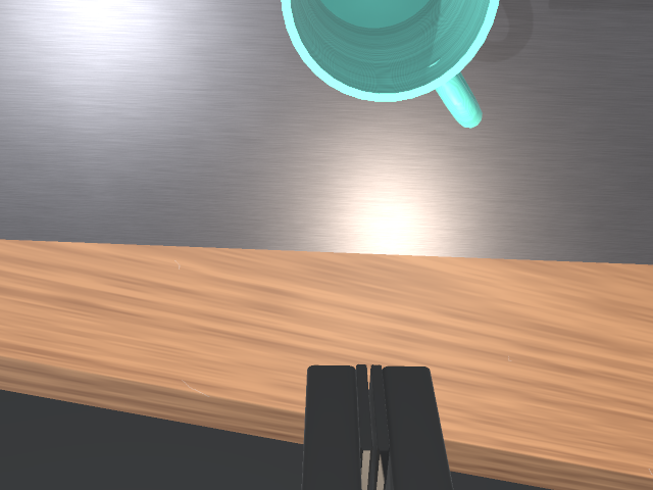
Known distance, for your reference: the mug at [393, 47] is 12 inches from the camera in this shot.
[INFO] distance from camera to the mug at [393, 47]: 12 inches
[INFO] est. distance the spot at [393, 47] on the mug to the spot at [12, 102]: 9.9 inches
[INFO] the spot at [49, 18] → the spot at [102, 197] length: 4.8 inches
